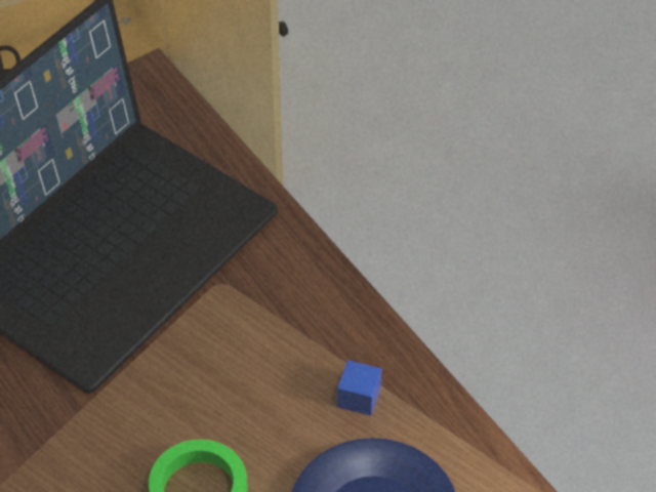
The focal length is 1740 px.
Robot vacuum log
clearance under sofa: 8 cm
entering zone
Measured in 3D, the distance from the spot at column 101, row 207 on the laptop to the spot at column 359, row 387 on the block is 41 cm.
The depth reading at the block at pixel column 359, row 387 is 189 cm.
